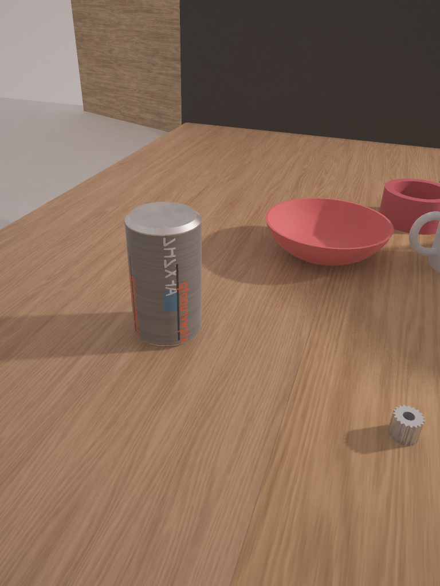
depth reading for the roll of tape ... 67.2 cm
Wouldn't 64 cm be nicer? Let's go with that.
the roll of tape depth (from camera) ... 67.2 cm
